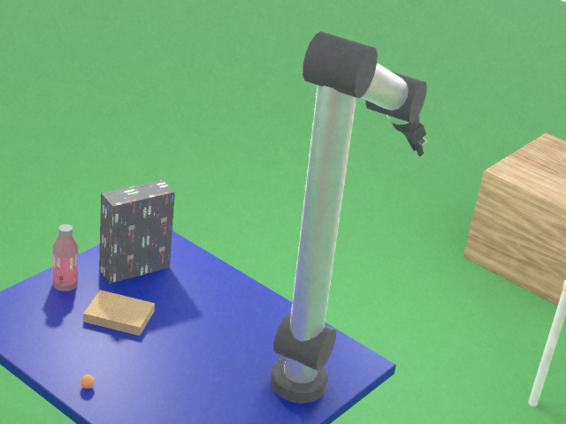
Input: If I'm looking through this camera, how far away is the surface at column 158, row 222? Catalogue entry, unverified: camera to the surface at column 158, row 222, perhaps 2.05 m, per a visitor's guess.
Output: 2.44 m
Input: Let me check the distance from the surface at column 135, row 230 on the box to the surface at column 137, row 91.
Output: 2.48 m
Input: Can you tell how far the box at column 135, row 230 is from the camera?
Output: 2.41 m
